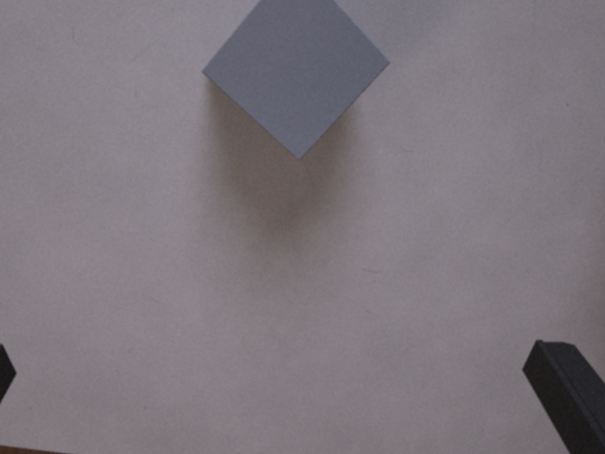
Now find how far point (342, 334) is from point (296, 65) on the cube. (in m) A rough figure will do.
around 0.13 meters
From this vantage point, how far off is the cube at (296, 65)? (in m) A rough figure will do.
around 0.13 meters
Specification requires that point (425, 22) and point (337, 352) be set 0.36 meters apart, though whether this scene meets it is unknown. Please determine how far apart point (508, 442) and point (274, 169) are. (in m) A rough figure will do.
around 0.2 meters
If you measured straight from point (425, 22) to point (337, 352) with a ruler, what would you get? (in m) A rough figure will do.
around 0.14 meters
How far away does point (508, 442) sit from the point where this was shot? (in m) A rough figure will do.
around 0.25 meters
